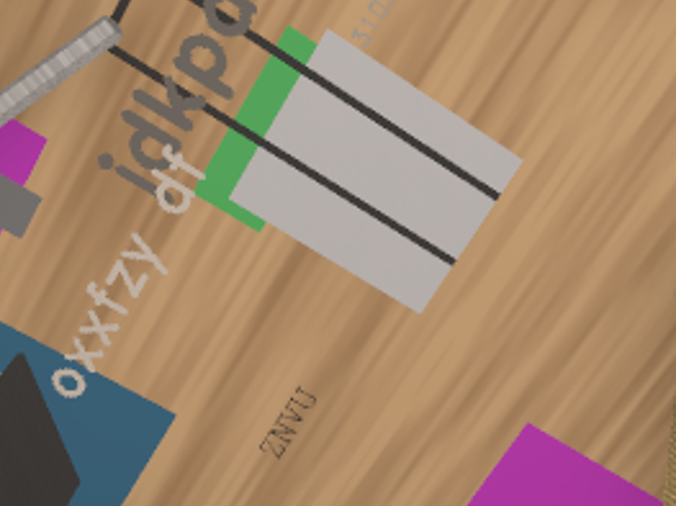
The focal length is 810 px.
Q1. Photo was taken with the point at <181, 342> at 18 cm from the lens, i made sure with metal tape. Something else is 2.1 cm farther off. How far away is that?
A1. Going by the figure you gave, it's 20.1 cm.

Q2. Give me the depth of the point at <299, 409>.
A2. That's 18 cm.

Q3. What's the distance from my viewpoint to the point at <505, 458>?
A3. 17.7 cm.

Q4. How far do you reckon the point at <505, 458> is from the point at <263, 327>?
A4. I get 6 cm.

